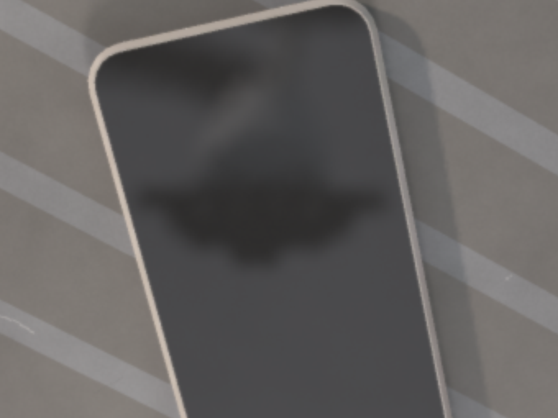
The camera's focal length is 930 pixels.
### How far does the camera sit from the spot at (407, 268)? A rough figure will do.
Approximately 24 centimeters

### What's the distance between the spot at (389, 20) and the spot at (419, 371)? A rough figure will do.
Approximately 9 centimeters

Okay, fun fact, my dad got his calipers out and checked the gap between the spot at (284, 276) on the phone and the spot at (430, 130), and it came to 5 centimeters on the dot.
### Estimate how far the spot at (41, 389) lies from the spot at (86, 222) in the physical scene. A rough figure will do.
Approximately 5 centimeters

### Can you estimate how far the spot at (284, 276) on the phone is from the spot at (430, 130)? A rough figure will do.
5 centimeters

